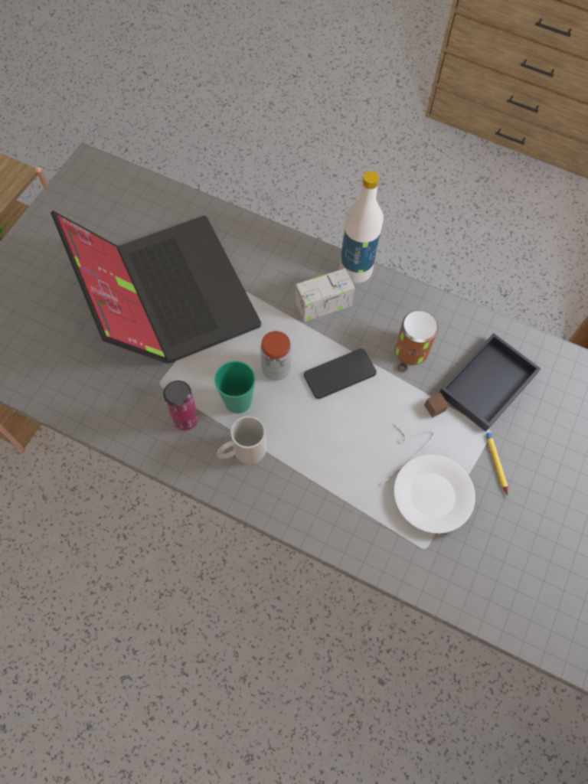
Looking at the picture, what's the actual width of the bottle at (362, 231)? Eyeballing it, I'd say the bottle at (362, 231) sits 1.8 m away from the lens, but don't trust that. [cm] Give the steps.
Distance from the camera ~ 142.4 cm
Opposite edges: (345, 223), (381, 230)
Span in pixels = sqrt((381 - 345)**2 + (230 - 223)**2) = 37 px
Focal length ~ 700 px
Physical span = distance from the camera * span in pixels / focal length = 142.4 * 37 / 700 = 7.5 cm
